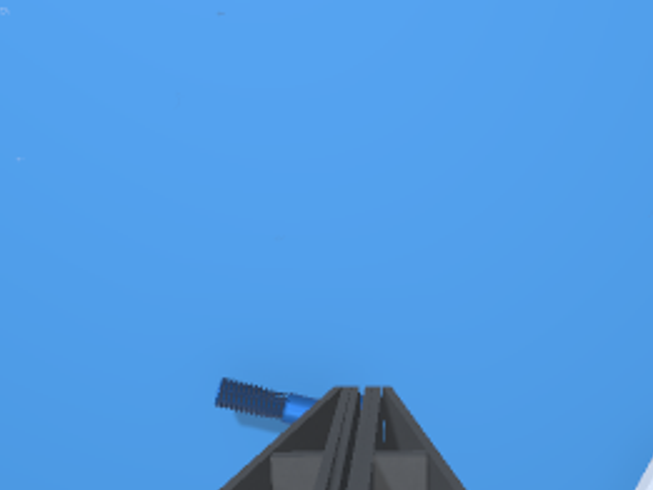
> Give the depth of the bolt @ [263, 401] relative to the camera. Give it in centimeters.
22.6 cm
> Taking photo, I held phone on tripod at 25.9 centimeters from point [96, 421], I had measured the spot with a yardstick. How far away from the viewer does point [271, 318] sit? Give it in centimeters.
24.5 cm
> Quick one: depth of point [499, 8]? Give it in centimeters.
21.8 cm
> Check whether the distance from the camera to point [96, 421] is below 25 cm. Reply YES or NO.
NO
